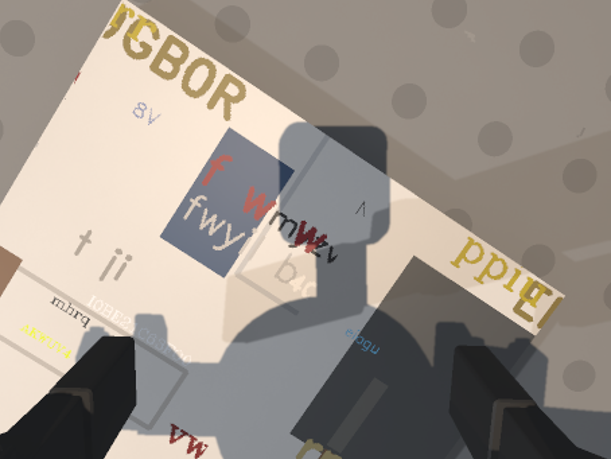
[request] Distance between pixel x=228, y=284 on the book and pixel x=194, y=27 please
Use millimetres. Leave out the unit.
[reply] 81
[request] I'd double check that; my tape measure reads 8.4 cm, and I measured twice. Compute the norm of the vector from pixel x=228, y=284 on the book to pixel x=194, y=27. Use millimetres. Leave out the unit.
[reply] 84
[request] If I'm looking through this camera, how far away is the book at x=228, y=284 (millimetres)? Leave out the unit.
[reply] 165
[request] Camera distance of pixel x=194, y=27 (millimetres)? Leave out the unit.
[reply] 166
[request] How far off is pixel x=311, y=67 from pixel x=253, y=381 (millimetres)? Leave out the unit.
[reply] 105
